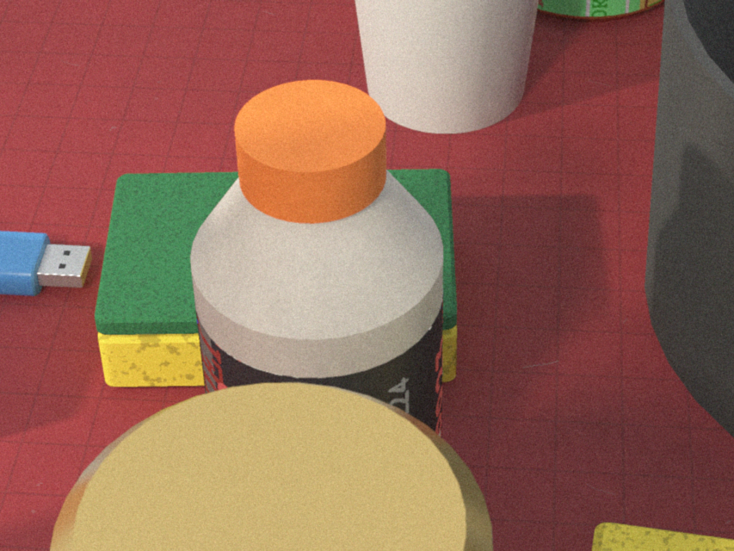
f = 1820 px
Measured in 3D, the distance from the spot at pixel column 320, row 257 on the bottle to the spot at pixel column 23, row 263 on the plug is 6 in.
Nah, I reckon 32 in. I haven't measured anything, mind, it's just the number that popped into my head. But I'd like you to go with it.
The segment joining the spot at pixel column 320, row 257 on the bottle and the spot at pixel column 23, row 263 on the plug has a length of 6 in.
